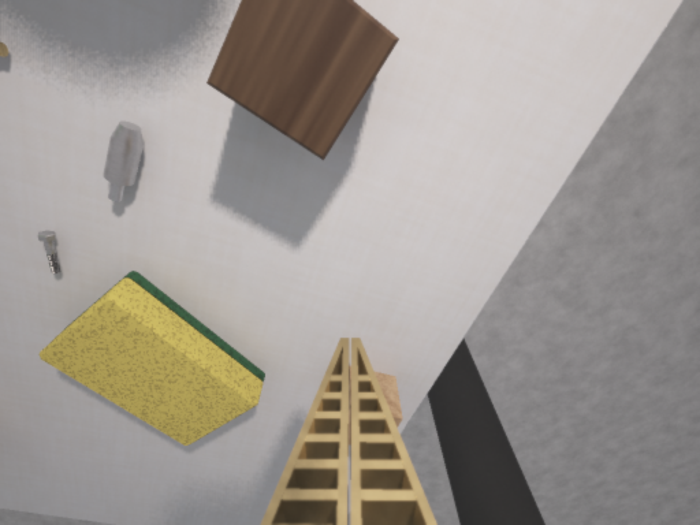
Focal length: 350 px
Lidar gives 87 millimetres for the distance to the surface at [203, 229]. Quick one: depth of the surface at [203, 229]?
87 millimetres.
